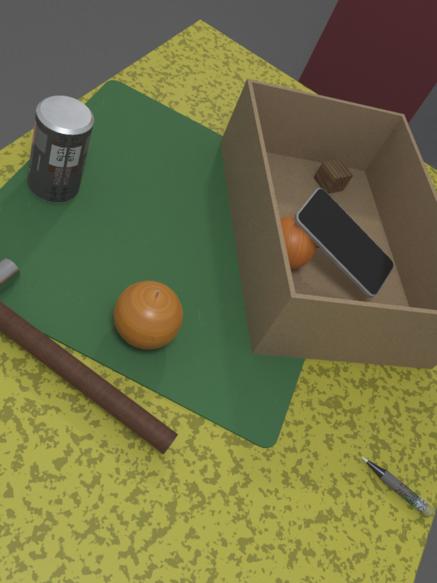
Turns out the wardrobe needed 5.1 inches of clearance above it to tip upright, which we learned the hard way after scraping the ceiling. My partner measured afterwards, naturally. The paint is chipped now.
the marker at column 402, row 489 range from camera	28.6 inches
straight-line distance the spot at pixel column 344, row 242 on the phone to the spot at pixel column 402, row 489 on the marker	12.4 inches
